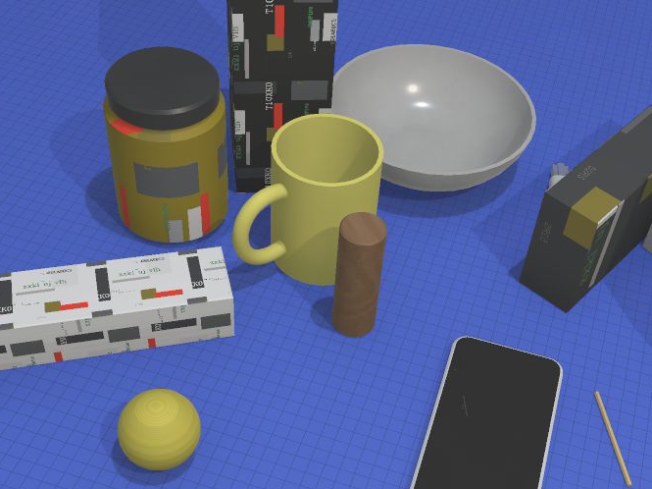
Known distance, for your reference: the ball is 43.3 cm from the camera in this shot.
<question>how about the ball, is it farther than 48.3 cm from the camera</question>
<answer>no</answer>
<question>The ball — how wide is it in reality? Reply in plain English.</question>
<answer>The ball has a width of 3.7 cm.</answer>
